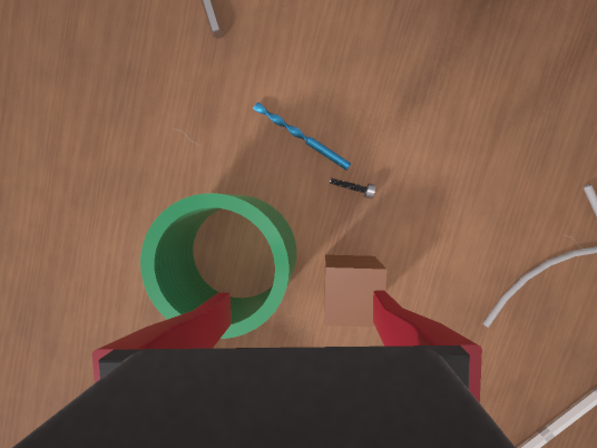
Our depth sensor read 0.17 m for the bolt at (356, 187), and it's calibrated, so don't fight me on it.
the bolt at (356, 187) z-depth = 0.17 m
